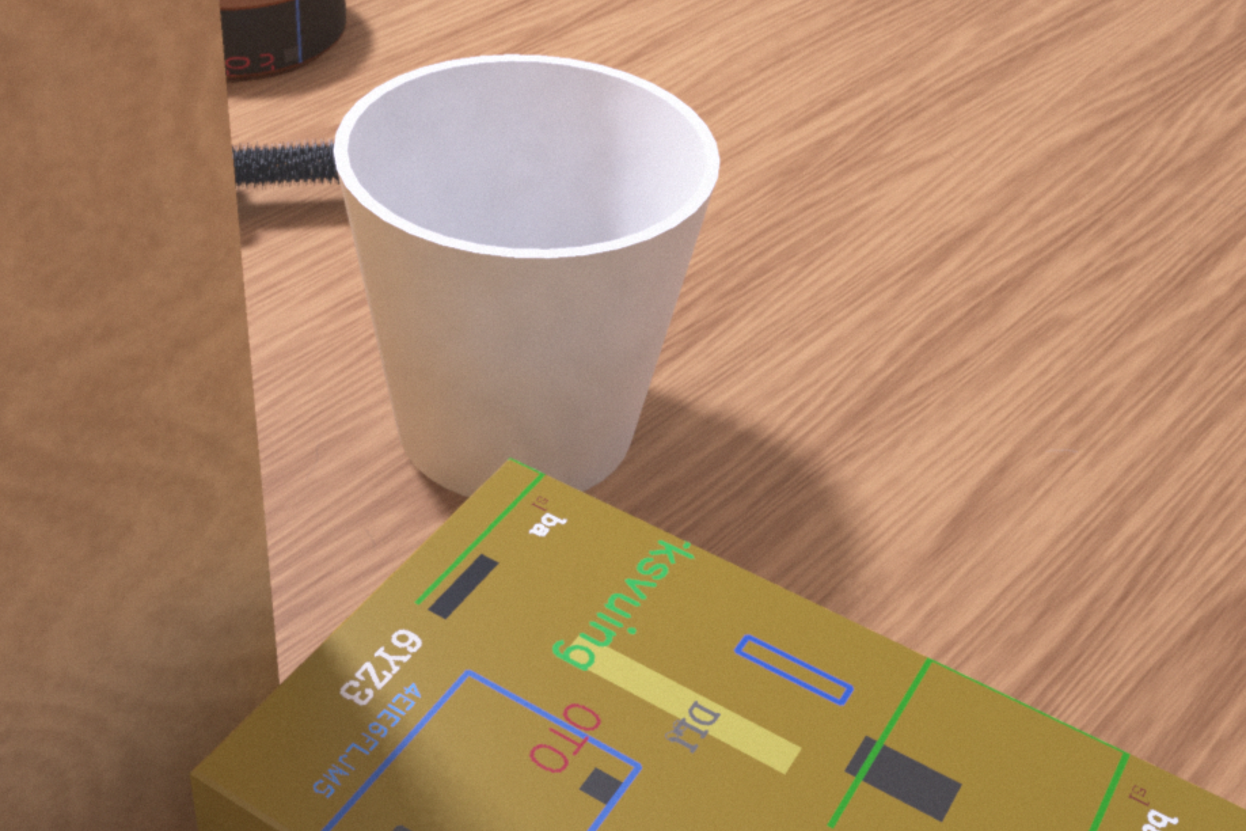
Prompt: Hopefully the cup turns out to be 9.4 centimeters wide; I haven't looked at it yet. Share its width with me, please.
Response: 8 centimeters.

